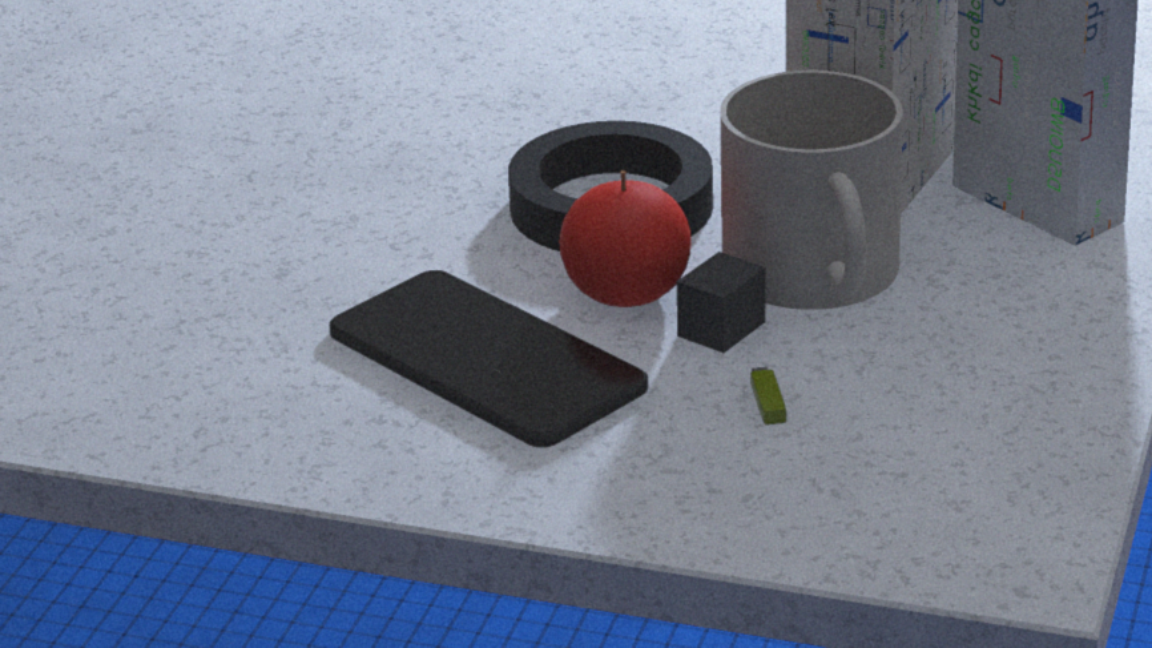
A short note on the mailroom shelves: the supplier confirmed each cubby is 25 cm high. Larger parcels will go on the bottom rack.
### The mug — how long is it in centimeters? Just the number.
13

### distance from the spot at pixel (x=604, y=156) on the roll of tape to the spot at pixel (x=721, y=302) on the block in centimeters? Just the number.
20

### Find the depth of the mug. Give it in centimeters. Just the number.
141

